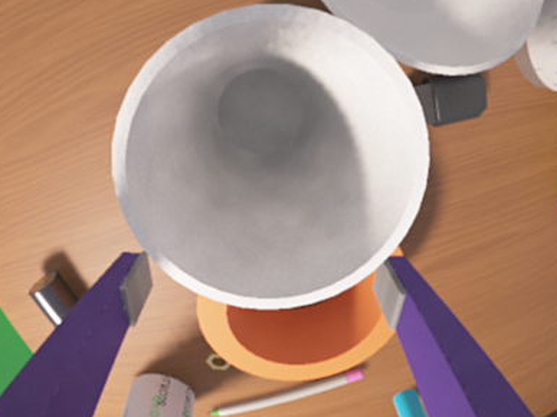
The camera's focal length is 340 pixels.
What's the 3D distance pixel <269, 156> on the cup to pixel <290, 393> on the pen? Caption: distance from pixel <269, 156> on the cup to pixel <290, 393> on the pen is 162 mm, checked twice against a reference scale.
162 mm
